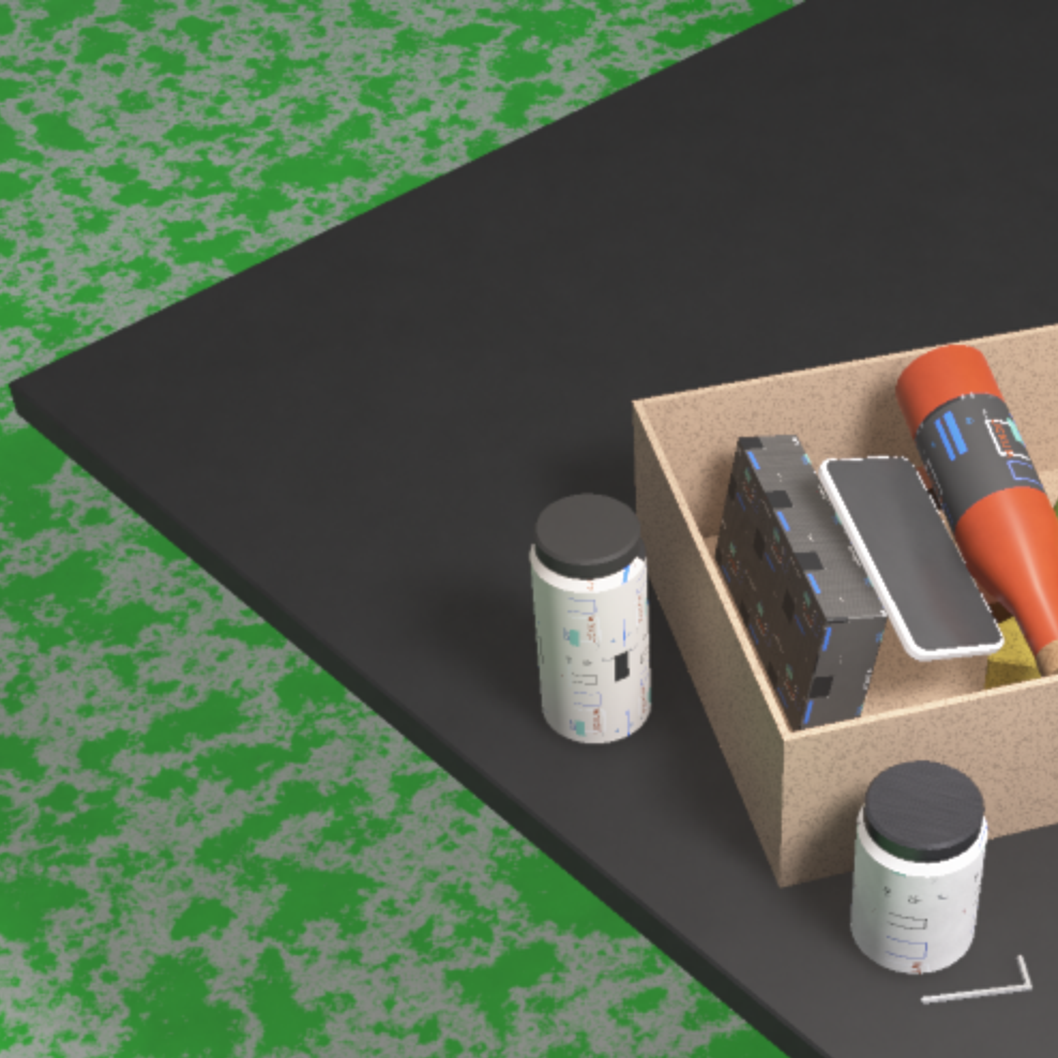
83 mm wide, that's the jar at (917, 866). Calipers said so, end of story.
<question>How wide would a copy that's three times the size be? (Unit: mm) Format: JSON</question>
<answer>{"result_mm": 249}</answer>
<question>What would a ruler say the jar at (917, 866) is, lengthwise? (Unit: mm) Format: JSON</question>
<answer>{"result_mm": 145}</answer>
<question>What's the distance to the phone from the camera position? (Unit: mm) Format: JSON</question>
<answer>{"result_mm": 1637}</answer>
